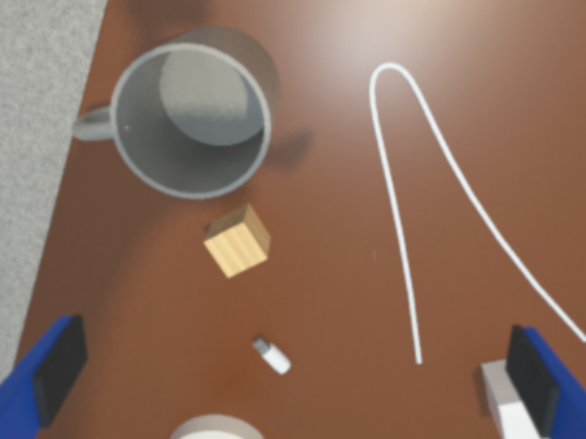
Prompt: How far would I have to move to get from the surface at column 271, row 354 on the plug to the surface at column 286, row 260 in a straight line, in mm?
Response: 79 mm

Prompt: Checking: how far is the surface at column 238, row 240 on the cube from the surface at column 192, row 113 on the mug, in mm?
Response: 91 mm

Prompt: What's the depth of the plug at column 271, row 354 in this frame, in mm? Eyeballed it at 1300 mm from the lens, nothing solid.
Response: 434 mm

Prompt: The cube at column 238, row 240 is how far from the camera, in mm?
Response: 369 mm

